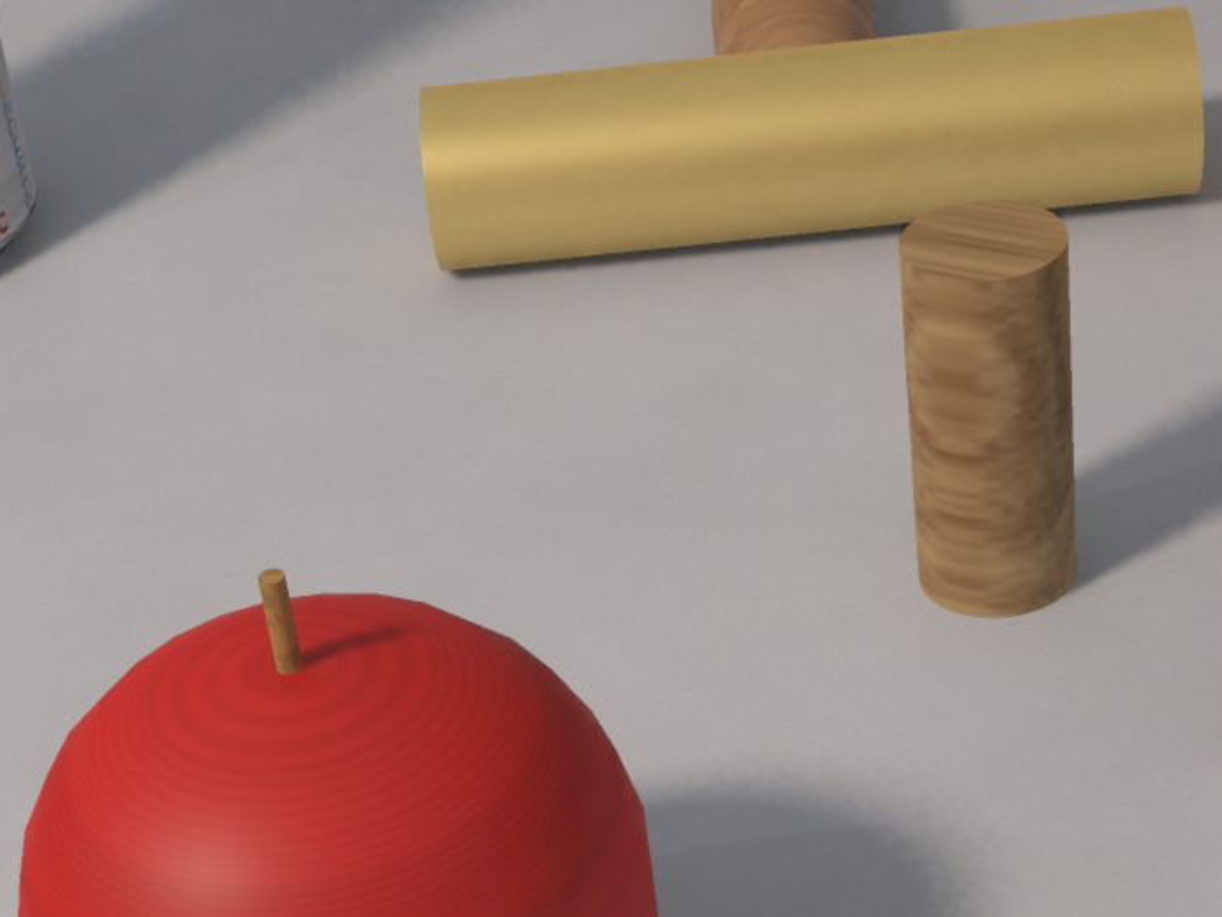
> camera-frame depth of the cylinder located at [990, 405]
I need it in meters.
0.376 metres
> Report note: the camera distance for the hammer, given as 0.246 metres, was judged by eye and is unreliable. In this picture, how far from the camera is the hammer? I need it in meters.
0.458 metres
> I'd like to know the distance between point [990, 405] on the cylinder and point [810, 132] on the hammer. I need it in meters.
0.096 metres
